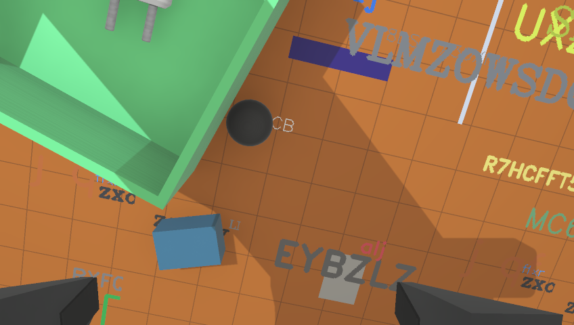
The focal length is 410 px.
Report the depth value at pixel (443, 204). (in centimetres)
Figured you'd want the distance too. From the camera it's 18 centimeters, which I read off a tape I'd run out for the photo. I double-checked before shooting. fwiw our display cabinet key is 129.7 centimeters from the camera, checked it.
18 centimeters
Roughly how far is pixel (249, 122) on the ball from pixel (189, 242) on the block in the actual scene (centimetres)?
5.6 centimeters
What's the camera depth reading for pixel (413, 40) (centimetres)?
16.3 centimeters
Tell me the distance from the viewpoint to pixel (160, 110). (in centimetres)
16.7 centimeters
